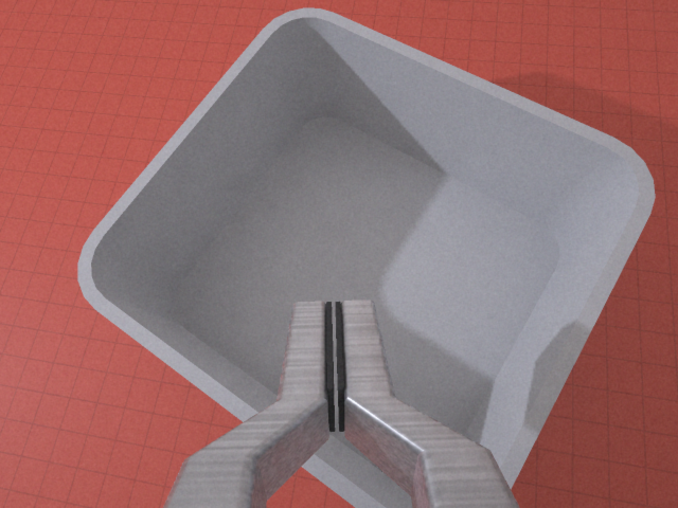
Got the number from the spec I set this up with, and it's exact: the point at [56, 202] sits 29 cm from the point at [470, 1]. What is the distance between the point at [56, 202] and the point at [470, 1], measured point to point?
29 cm.
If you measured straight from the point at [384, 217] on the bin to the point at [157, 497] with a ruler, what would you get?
Around 17.9 cm.
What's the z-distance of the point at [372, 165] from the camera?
Around 25.7 cm.
